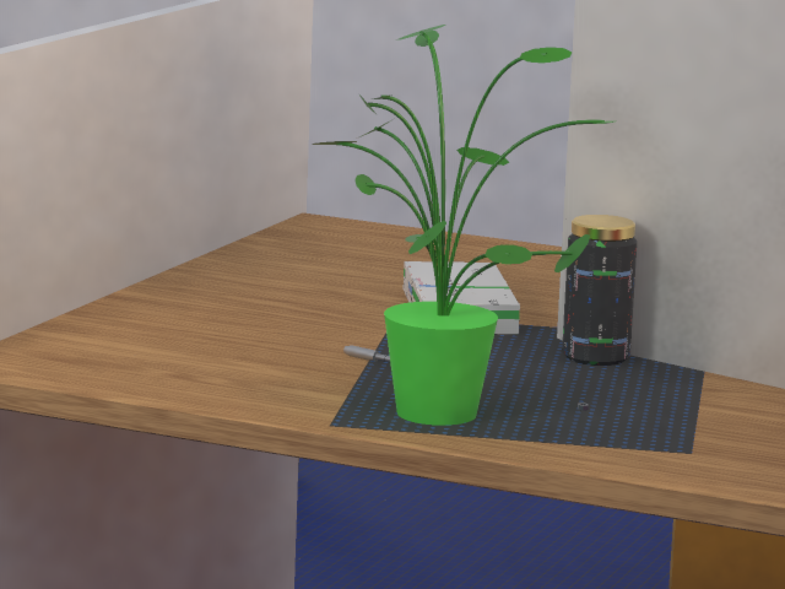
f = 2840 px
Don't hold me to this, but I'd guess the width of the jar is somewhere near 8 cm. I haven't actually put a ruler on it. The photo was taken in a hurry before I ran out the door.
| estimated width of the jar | 7 cm. |
